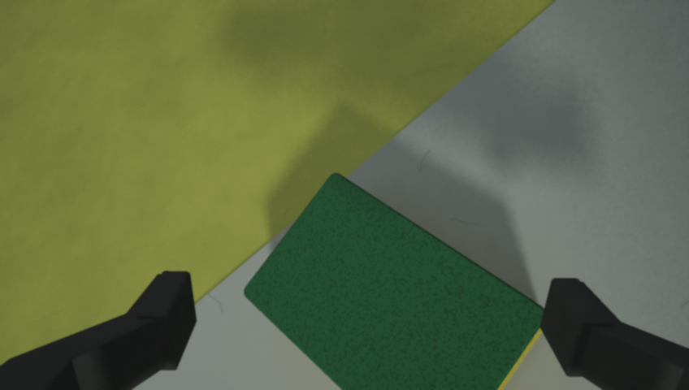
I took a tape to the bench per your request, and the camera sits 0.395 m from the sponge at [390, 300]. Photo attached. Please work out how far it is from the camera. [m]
0.395 m
